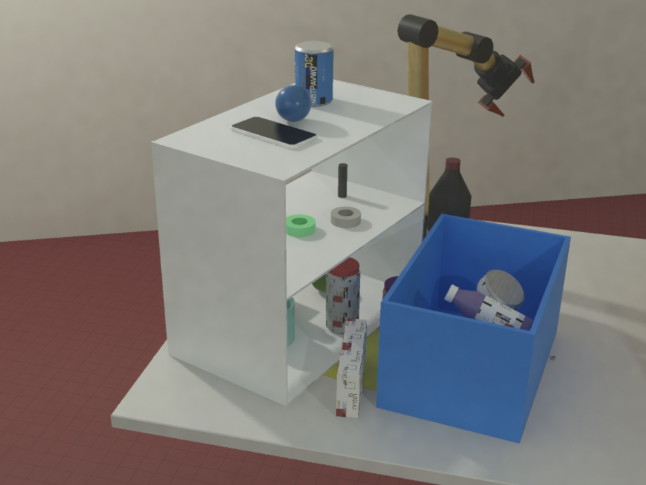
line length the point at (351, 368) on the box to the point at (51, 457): 5 feet.
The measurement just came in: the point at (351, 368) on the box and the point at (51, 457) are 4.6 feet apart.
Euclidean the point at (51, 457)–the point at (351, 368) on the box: 4.6 feet.
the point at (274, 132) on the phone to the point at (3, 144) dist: 7.7 feet.
